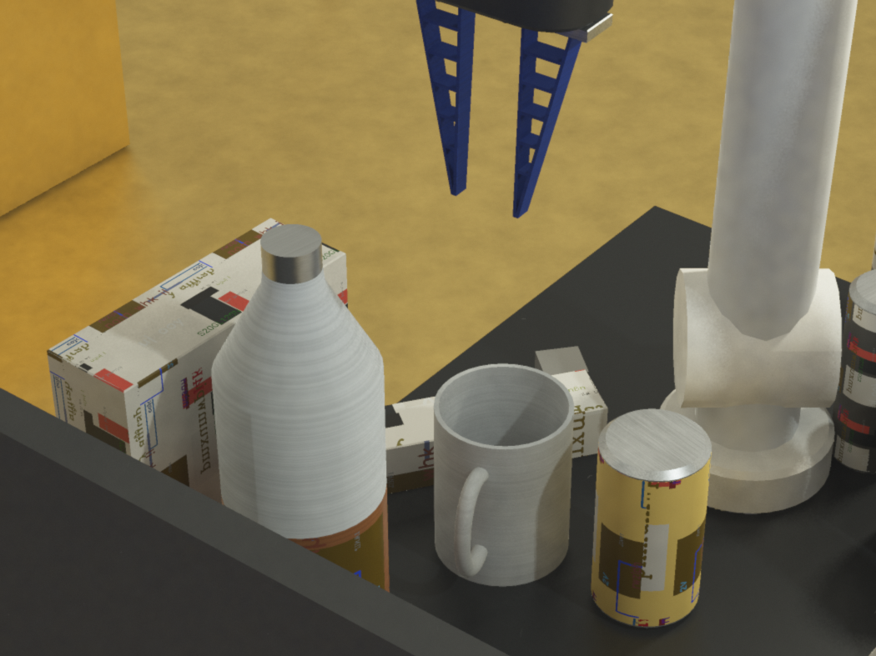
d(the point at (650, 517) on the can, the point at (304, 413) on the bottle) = 252 mm.
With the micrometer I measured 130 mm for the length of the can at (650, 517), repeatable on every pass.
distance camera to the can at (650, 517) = 1196 mm.
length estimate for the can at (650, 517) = 130 mm.
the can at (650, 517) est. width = 63 mm.
